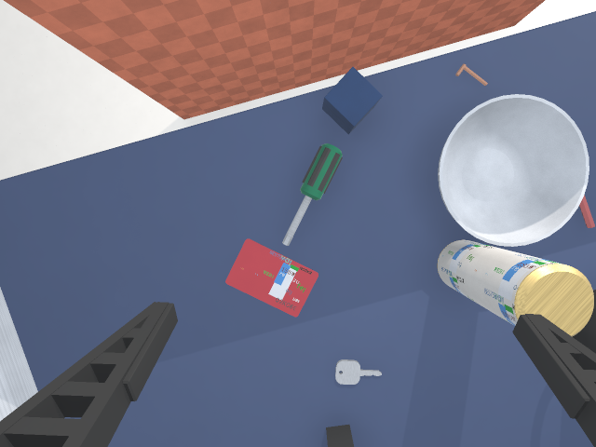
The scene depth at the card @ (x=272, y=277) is 0.343 m.
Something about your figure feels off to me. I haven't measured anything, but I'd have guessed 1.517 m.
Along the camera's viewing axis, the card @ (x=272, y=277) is 0.343 m out.
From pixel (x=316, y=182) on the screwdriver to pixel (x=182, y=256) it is 0.161 m.
